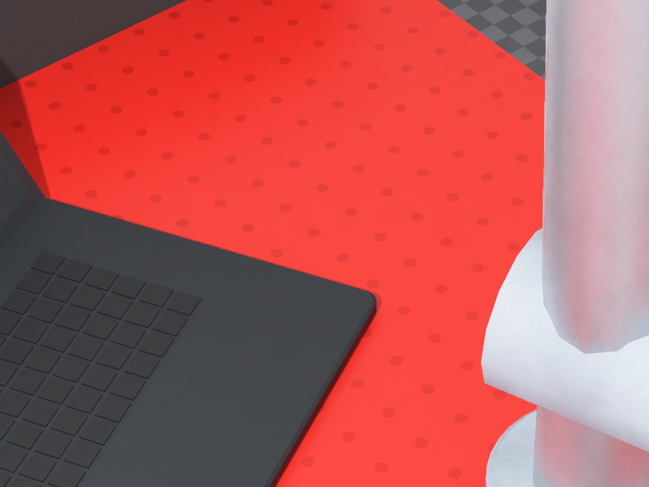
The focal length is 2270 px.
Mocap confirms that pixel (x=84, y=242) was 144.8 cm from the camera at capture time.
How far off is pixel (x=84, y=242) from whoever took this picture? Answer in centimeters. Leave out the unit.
144.8
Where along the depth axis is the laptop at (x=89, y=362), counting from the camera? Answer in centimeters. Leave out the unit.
137.2
